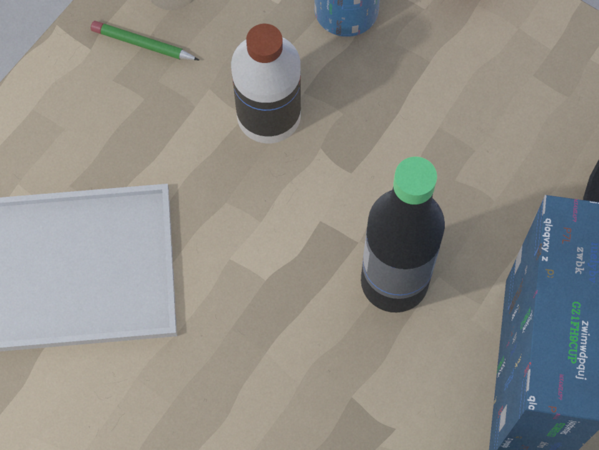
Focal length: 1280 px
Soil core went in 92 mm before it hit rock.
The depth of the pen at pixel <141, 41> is 1200 mm.
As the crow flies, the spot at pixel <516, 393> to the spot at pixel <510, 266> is 210 mm.
